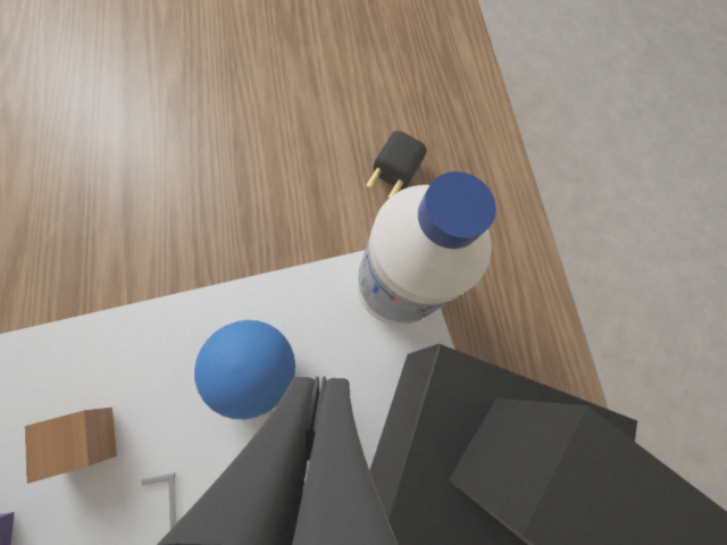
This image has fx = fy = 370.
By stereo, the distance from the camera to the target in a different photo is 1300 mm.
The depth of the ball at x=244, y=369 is 193 mm.
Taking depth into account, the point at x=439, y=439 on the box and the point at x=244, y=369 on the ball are 103 mm apart.
